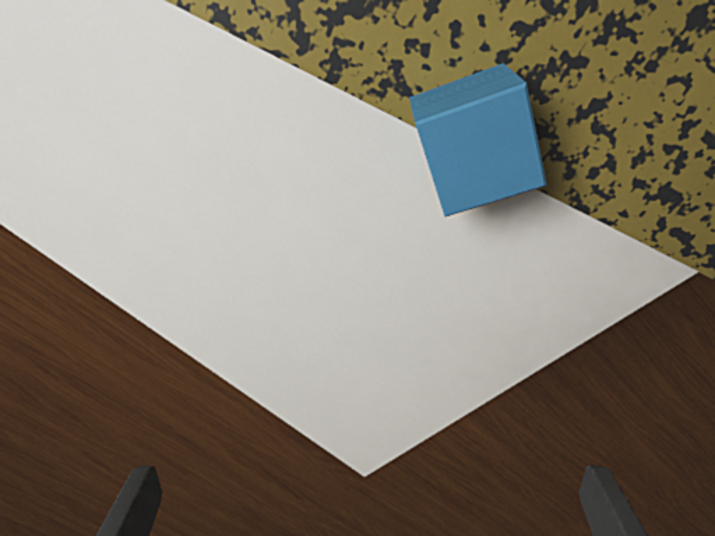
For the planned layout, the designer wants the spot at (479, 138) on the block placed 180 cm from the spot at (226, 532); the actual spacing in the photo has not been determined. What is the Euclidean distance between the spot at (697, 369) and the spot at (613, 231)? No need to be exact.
Around 120 cm.
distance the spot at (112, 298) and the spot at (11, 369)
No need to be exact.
Around 124 cm.
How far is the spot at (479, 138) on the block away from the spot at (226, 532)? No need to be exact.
Around 178 cm.
